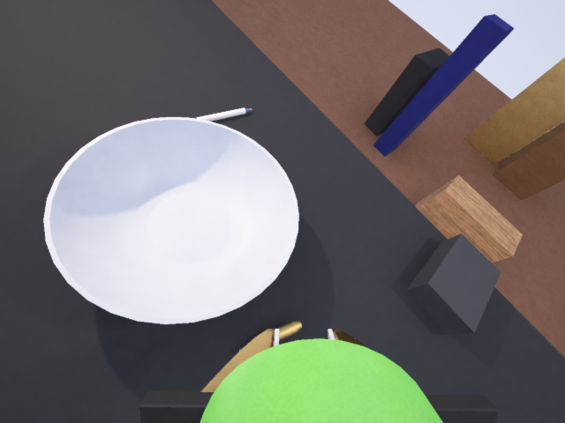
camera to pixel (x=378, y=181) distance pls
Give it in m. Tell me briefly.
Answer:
Estimated at 0.359 metres.
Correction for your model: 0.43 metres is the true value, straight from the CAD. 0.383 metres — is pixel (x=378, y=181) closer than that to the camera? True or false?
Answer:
False
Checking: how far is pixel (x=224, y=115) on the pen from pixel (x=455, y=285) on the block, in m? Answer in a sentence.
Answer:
I get 0.403 metres.
